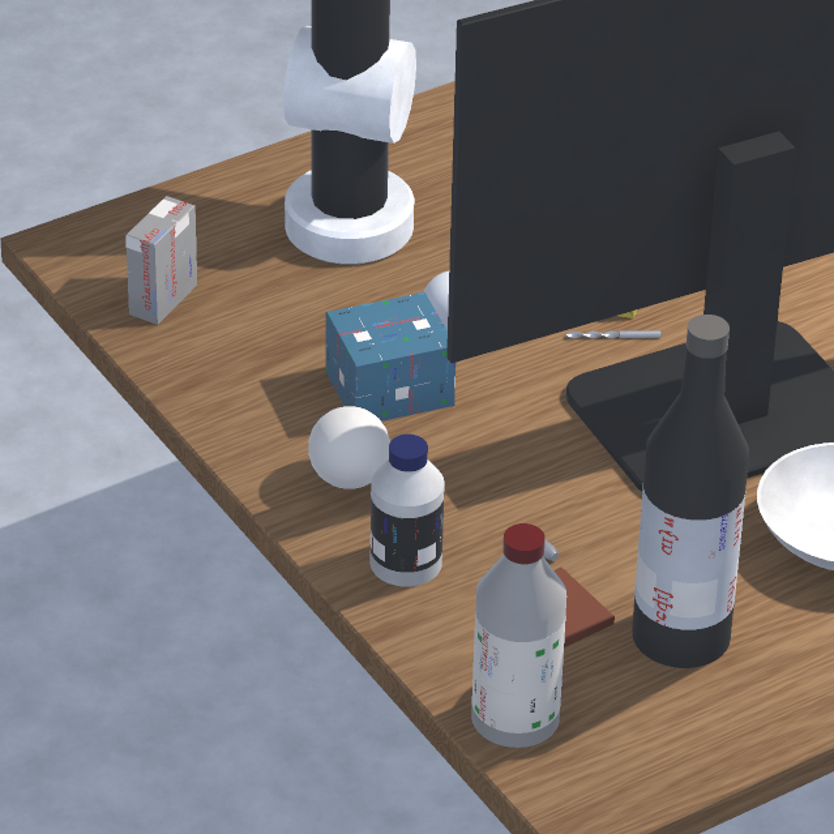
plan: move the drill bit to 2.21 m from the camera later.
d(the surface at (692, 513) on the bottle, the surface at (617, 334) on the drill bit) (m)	0.44
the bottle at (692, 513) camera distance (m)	2.55
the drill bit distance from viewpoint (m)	2.97
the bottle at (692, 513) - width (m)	0.07
